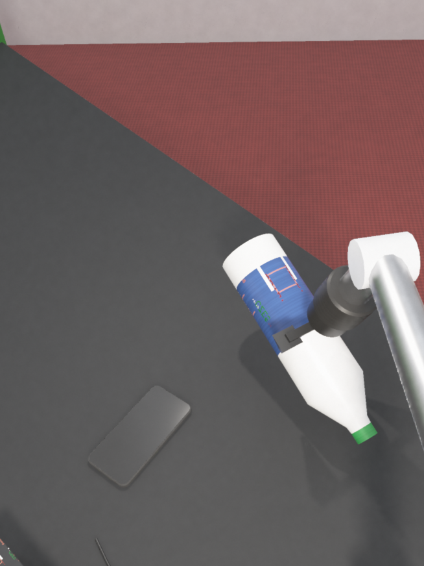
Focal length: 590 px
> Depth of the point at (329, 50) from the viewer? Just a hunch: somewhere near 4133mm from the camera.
3265mm
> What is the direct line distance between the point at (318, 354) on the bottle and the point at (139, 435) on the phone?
282mm
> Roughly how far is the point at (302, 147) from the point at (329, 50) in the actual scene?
934mm
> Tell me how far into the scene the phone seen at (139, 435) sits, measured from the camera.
847mm
